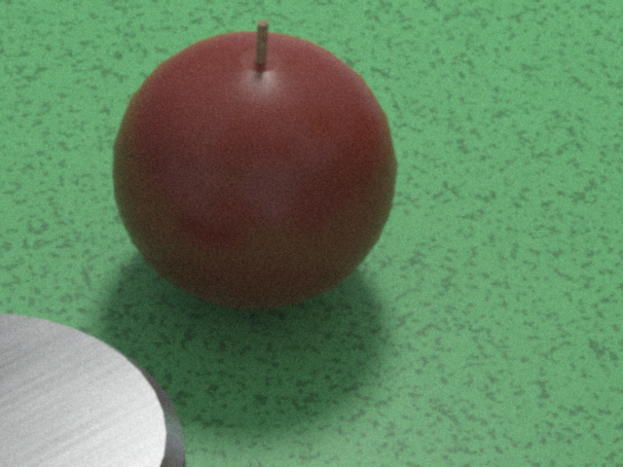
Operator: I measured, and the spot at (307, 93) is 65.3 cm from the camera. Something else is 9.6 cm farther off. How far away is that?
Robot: 74.9 cm
